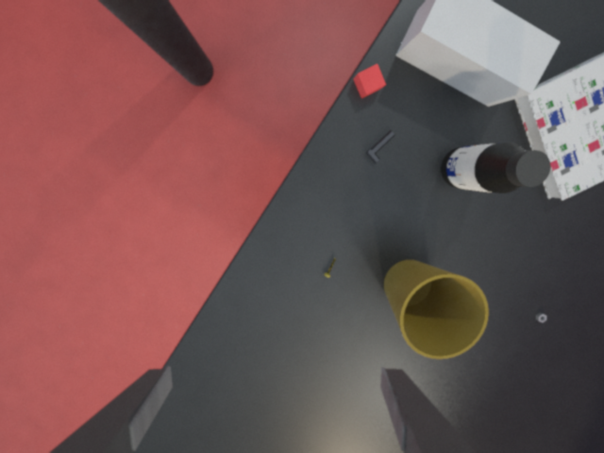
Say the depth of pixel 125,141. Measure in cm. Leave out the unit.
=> 101.8
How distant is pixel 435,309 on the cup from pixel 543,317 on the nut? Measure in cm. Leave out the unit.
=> 16.1
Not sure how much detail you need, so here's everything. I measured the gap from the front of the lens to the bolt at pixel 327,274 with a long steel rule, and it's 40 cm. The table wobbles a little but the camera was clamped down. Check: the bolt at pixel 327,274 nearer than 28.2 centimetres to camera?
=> no
